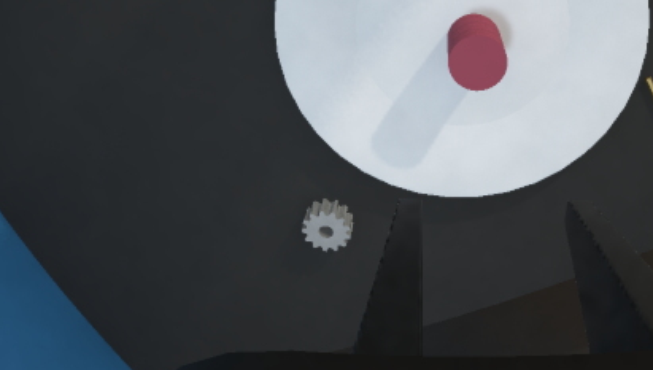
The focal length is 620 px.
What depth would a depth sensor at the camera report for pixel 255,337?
623 millimeters
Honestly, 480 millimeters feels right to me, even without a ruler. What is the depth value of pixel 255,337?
623 millimeters
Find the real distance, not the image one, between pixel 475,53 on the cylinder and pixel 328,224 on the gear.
198 millimeters
